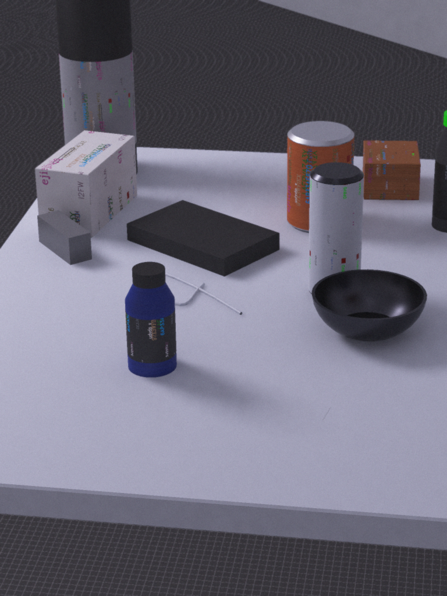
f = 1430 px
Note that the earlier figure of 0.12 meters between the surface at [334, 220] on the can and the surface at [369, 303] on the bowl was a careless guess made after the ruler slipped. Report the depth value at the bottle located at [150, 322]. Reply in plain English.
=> Roughly 1.29 meters from the viewpoint.
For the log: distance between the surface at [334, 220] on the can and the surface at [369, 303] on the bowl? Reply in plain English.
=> They're about 0.09 meters apart.
